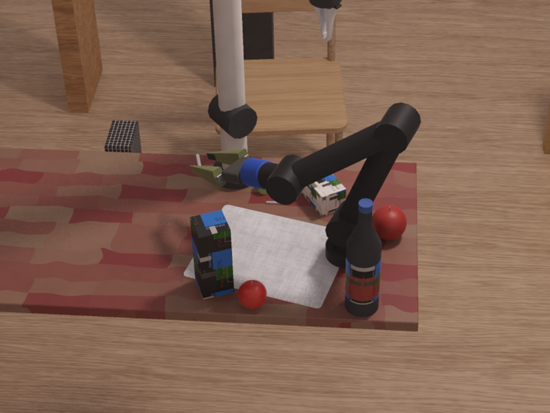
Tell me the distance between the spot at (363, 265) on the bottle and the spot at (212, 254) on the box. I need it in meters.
0.34
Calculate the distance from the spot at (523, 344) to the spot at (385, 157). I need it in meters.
1.5
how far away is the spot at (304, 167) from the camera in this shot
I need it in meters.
2.6
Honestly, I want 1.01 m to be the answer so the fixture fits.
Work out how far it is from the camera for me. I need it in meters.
2.6
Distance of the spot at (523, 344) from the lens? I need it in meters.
3.86
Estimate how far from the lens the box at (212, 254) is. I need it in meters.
2.67
